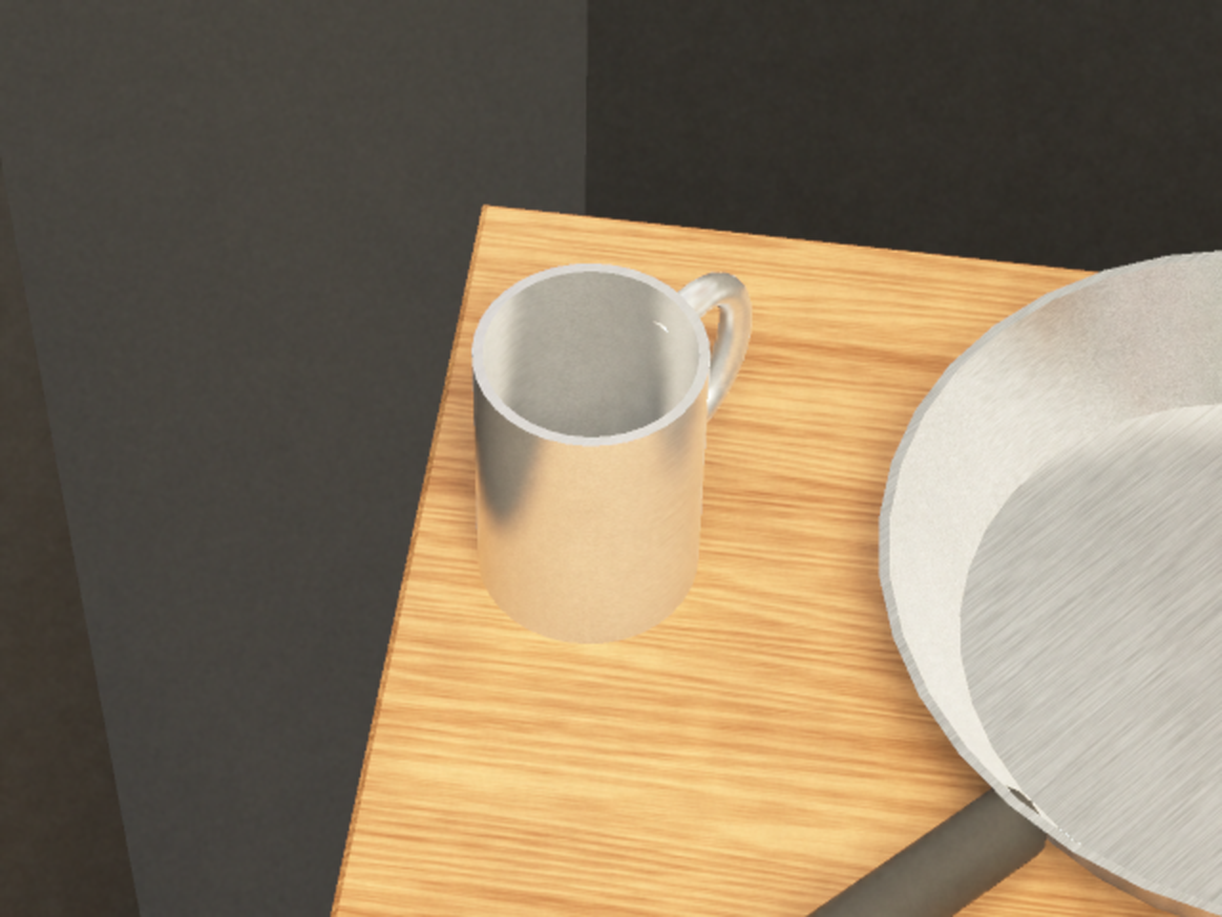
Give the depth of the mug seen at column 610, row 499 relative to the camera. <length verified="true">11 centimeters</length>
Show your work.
Physical size ~ 11.0 cm (given)
Endpoints: (592, 642), (616, 266)
Size in pixels = sqrt((616 - 592)**2 + (642 - 266)**2) = 377 px
Focal length ~ 3380 px
Distance = focal length * physical size / size in pixels = 3380 * 11.0 / 377 = 98.6 cm
